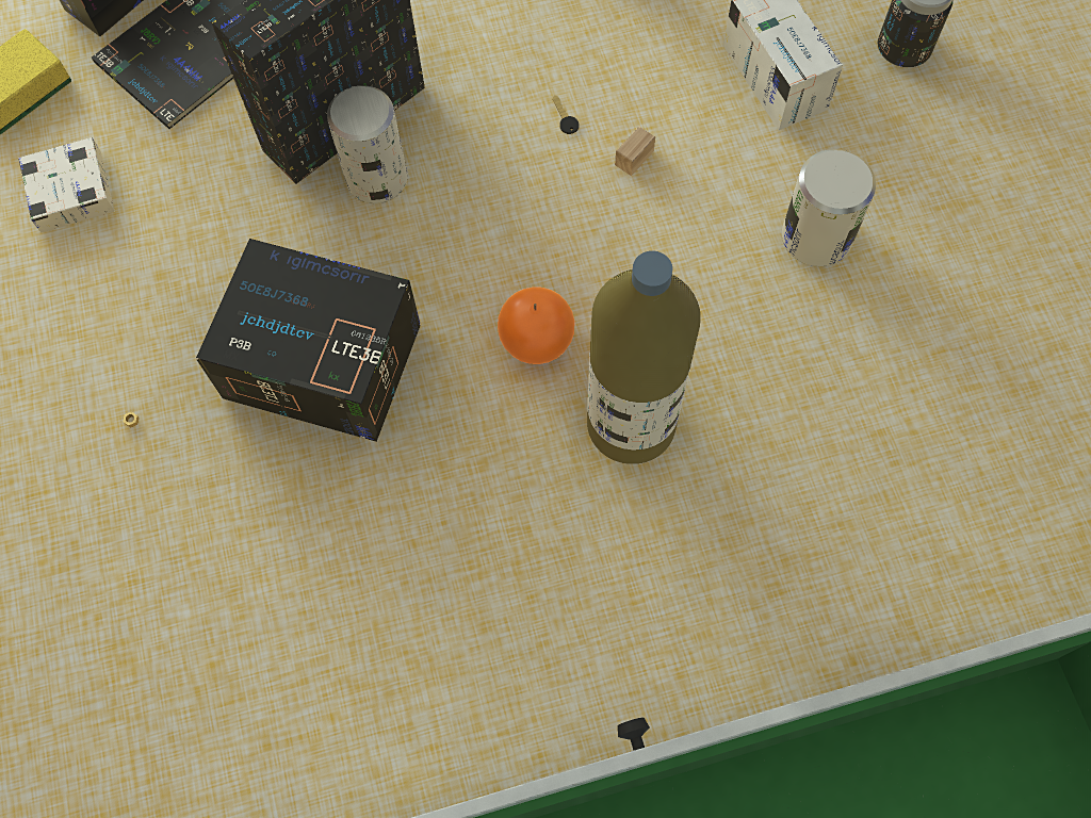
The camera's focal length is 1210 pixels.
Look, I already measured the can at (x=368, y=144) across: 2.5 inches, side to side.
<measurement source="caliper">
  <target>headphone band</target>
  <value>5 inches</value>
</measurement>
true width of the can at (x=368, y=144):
2.5 inches
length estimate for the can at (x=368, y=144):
5 inches
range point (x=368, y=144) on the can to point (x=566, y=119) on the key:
9.7 inches
